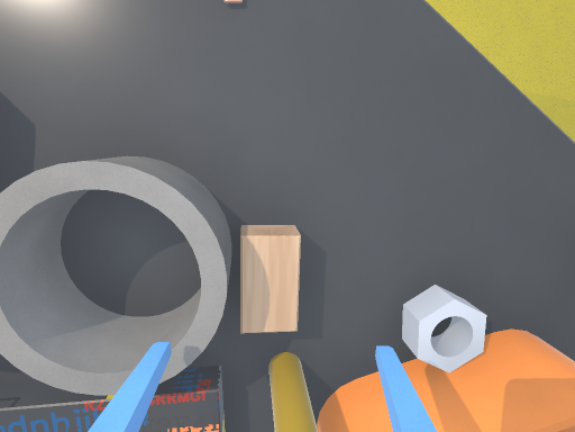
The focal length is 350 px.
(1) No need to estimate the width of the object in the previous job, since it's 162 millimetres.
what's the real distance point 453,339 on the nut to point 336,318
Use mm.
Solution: 70
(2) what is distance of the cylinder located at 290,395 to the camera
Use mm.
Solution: 170
